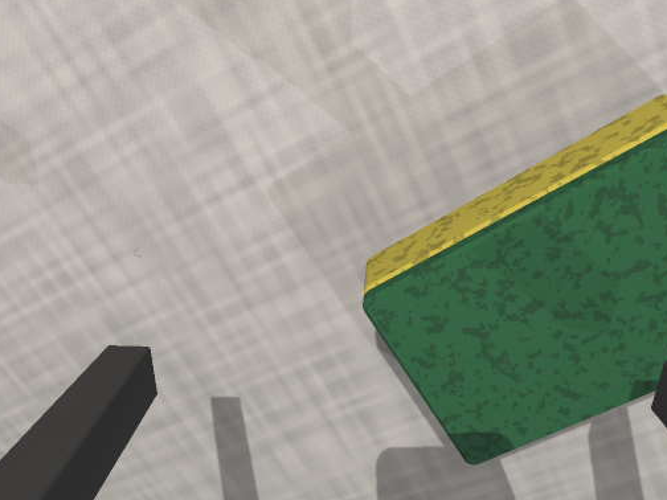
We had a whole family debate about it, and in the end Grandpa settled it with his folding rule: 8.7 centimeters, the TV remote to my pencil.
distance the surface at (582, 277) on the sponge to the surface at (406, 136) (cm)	5.5
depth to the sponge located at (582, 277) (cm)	11.2
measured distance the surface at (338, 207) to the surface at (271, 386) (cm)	6.4
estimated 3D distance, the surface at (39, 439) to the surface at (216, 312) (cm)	7.9
